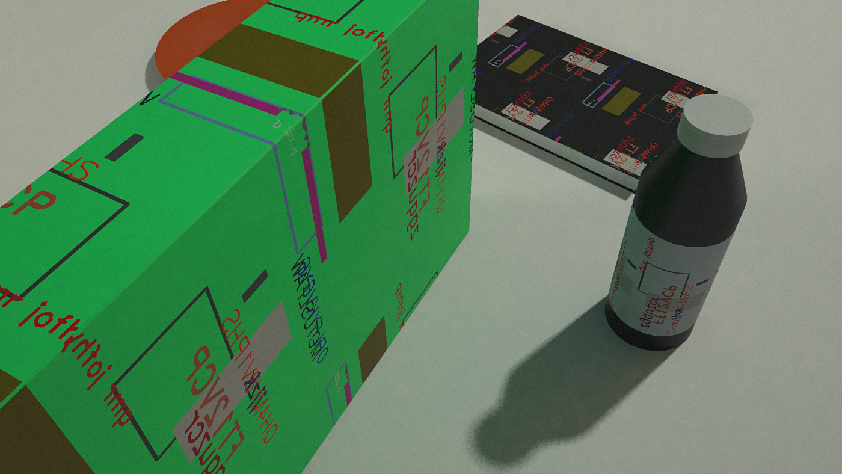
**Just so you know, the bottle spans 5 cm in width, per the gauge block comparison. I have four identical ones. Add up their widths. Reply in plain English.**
That would be 20 cm.

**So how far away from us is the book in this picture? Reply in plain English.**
It's 56.5 cm away.

